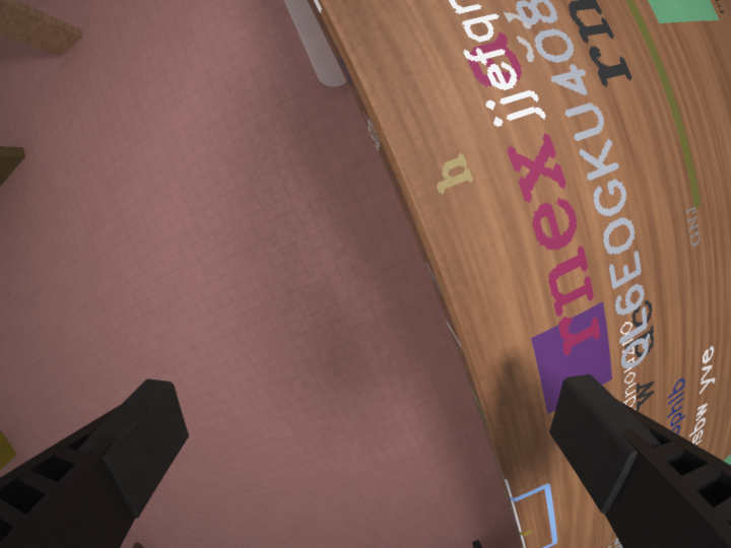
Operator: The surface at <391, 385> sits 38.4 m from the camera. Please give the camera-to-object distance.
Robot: Roughly 38.4 in. The 38.4 m figure must have the wrong number or unit.
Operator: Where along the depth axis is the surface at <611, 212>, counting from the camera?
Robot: 4.3 in
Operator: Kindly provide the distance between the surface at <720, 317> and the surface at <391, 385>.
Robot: 35.9 in
